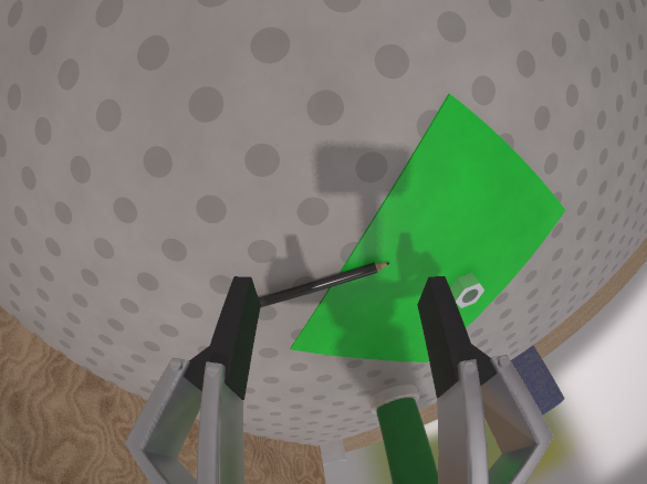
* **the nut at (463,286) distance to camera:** 24 centimetres
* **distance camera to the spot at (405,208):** 20 centimetres
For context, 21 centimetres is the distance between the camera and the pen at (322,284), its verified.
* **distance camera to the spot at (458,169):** 17 centimetres
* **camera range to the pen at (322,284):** 21 centimetres
